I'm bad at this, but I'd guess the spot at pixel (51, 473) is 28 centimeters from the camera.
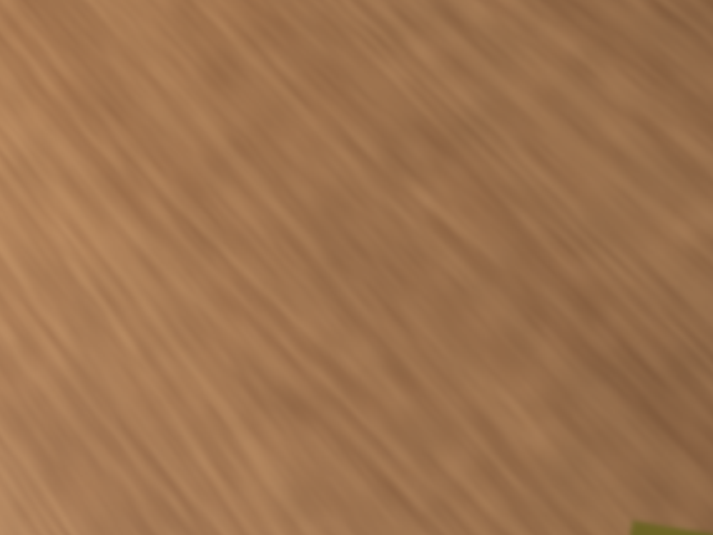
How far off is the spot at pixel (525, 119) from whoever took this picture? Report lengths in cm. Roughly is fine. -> 26
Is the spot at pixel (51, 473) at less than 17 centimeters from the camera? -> no
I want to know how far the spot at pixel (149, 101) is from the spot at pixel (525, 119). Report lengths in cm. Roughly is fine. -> 8
